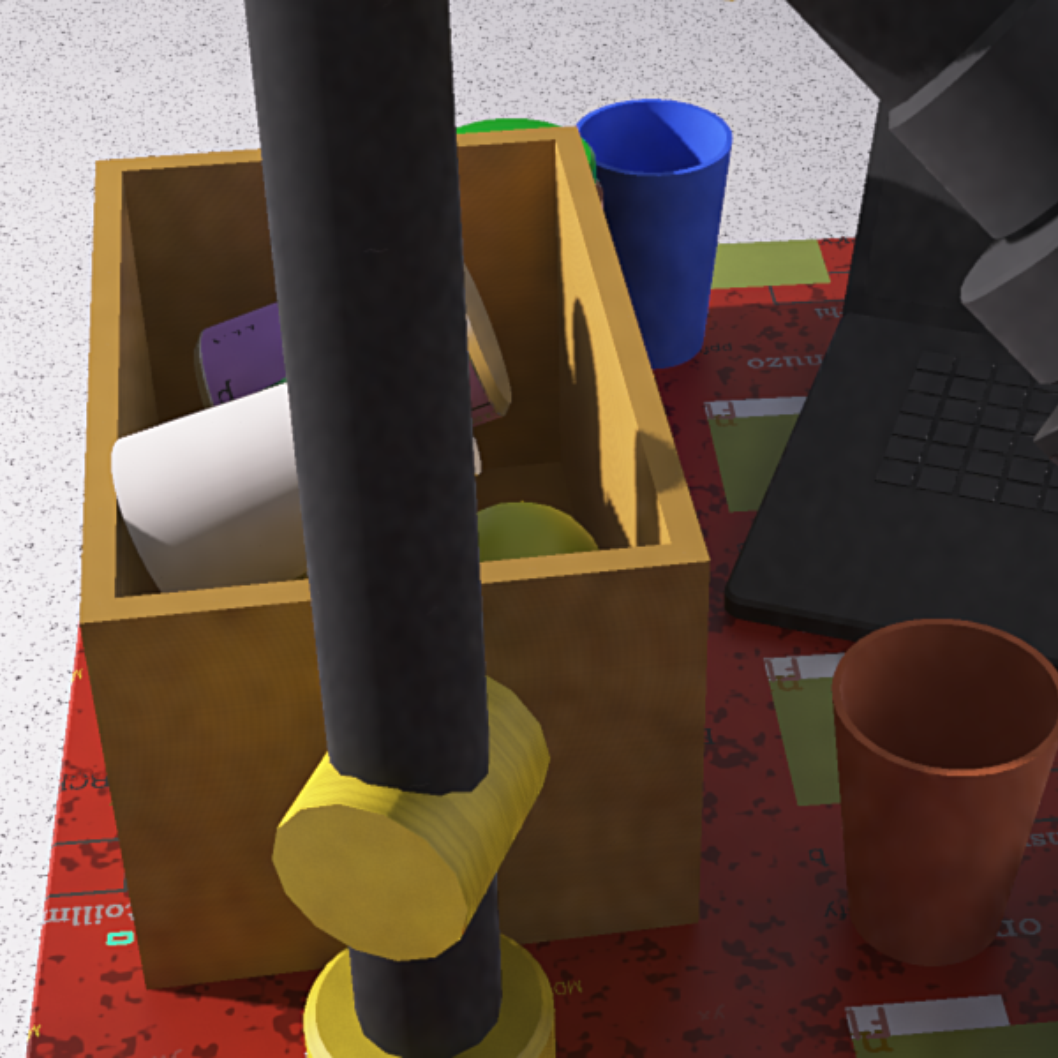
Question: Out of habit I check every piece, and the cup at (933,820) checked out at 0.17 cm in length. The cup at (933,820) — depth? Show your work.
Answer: 0.17 cm can't be right, so I'll go by the picture.
Actual span: about 12.4 cm
Edges: (950, 619), (950, 963)
Apparent span = 963 - 619 = 344 px
Focal length: about 2340 px
Distance from the camera = focal length * actual span / apparent span = 2340 * 12.4 / 344 = 84.3 cm
